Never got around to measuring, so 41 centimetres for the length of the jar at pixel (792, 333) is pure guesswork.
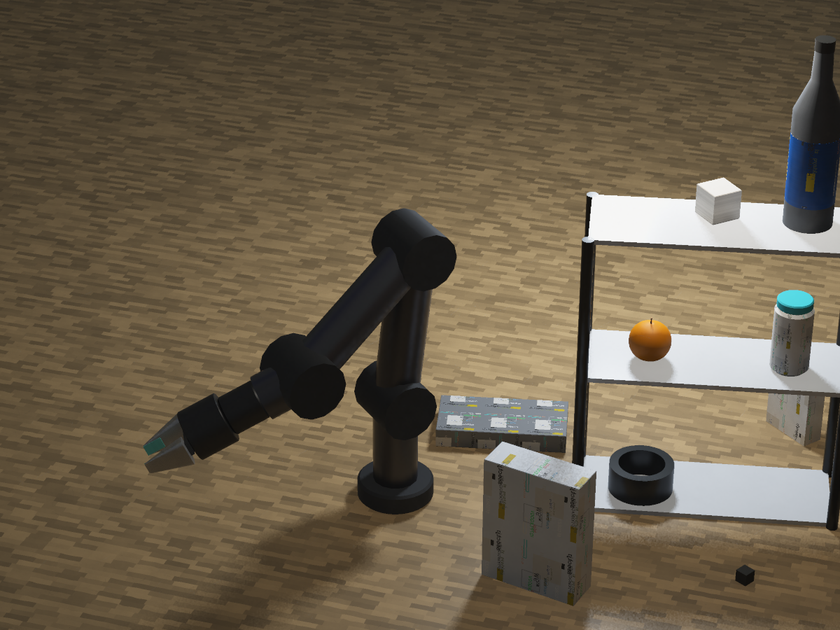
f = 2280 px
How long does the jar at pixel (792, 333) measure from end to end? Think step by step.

Depth ≈ 352.7 cm
Edges: (788, 376), (796, 290)
Apparent size = √((796 - 788)² + (376 - 290)²) = 86 px
True size = depth · apparent size / focal length = 352.7 · 86 / 2280 = 13.3 cm
